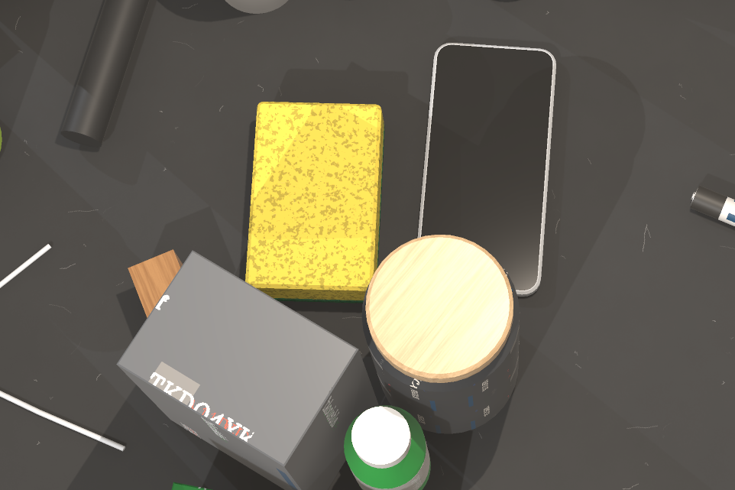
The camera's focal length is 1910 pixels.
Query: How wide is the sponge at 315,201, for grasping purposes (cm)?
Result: 7.4
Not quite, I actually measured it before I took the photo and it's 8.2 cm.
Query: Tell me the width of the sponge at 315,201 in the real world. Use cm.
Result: 8.2
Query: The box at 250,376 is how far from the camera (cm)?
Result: 103.4
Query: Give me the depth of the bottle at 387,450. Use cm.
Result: 108.1
